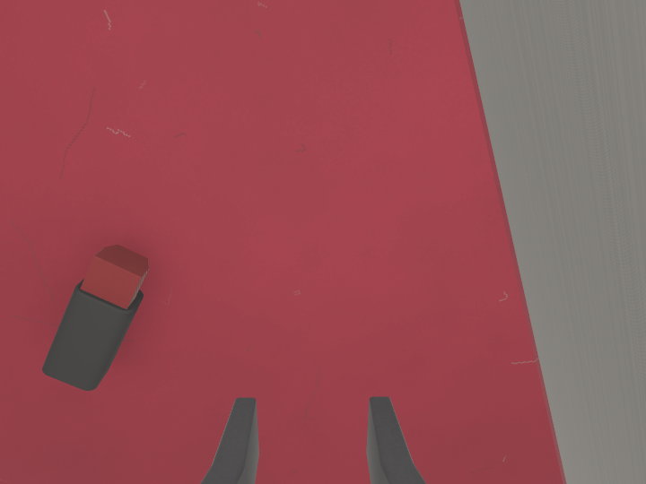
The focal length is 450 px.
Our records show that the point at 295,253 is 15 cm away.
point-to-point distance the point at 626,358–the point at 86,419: 48.5 cm
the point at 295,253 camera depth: 15 cm
